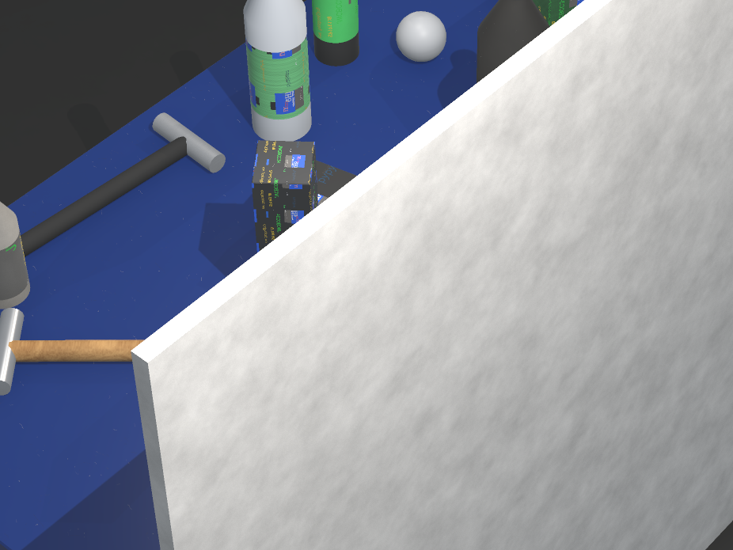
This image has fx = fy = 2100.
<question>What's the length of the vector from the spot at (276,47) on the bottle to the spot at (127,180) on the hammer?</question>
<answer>0.25m</answer>
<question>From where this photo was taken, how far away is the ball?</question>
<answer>2.74m</answer>
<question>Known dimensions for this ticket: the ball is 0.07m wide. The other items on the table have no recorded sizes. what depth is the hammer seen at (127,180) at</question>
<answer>2.77m</answer>
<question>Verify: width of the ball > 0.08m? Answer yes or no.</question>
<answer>no</answer>
